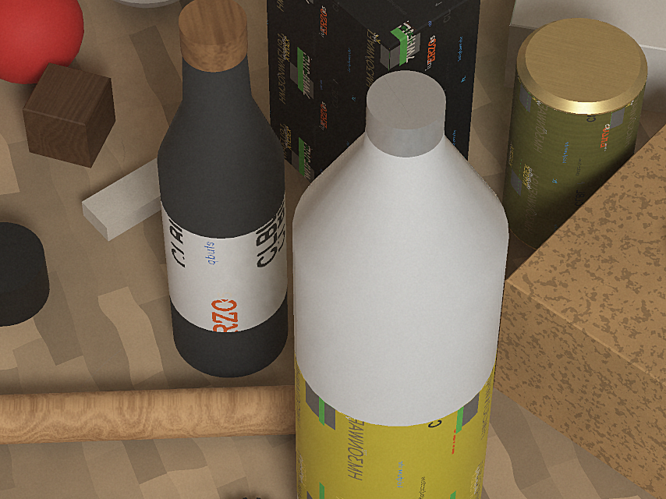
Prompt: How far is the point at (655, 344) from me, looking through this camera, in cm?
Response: Approximately 102.6 centimeters

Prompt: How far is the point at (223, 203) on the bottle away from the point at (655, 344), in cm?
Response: Approximately 21.3 centimeters

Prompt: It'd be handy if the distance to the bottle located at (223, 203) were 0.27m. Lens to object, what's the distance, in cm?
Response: Approximately 101.6 centimeters

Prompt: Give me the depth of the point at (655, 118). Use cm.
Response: Approximately 123.6 centimeters

